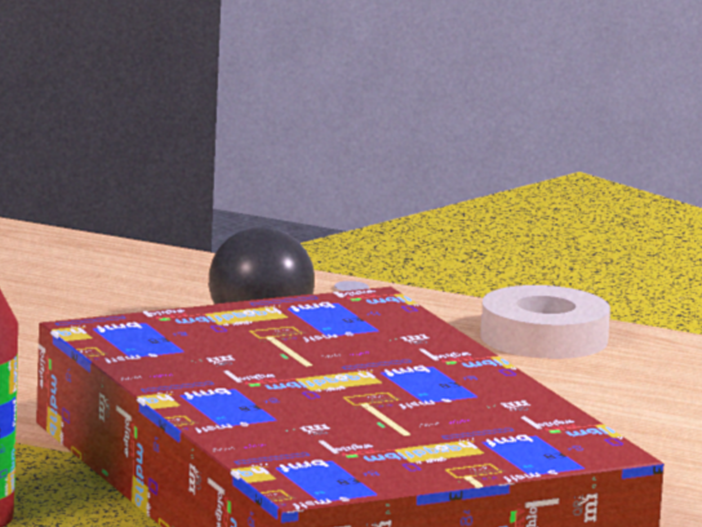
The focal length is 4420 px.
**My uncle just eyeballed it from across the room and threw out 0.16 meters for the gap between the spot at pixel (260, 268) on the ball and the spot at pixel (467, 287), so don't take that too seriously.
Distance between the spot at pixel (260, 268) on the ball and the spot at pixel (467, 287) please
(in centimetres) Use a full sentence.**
The vector from the spot at pixel (260, 268) on the ball to the spot at pixel (467, 287) has a length of 18 cm.

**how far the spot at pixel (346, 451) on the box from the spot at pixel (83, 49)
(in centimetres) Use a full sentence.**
The spot at pixel (346, 451) on the box and the spot at pixel (83, 49) are 84 cm apart.

